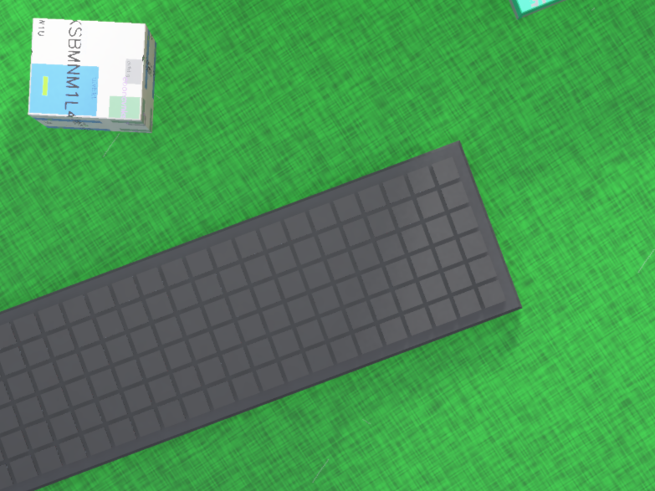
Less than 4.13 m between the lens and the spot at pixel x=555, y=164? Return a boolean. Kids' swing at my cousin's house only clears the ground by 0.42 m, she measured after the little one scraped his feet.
True.

